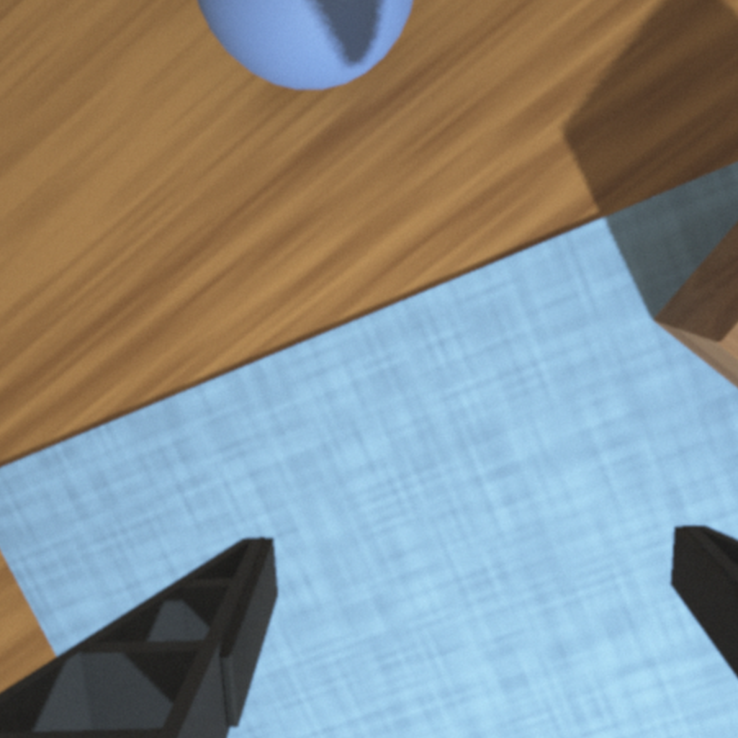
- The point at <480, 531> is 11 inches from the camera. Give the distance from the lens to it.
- 11 inches, going by the figure you gave.
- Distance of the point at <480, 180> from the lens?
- It's 10.1 inches away.
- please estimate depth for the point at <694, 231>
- The depth is 9.9 inches.
